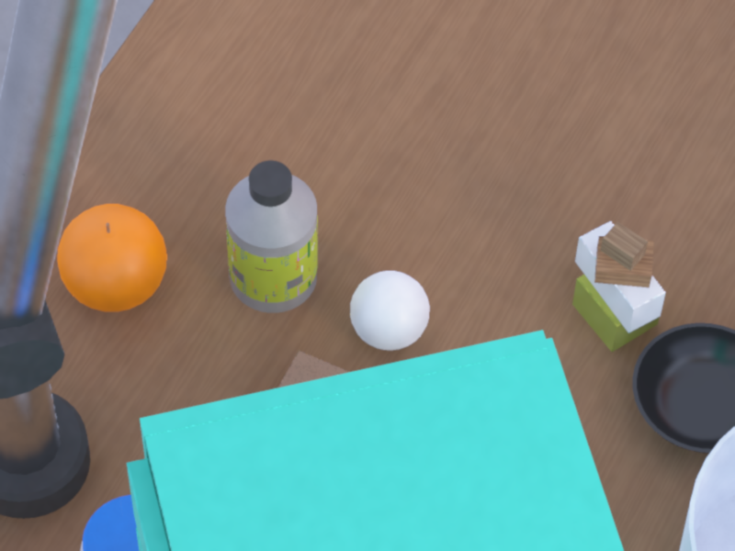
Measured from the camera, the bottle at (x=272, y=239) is 5.9 ft away.
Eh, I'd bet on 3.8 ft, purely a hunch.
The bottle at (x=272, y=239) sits 5.9 ft from the camera.
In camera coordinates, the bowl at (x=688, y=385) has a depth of 6 ft.
